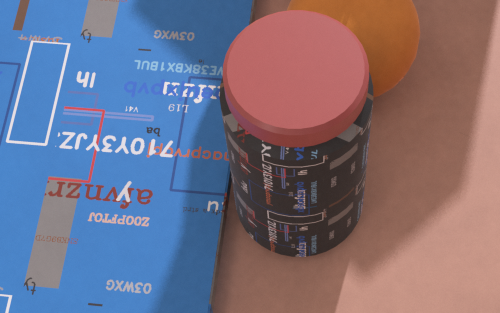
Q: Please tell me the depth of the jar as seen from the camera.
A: Approximately 0.451 m
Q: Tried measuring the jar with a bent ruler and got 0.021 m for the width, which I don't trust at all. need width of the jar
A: Approximately 0.067 m
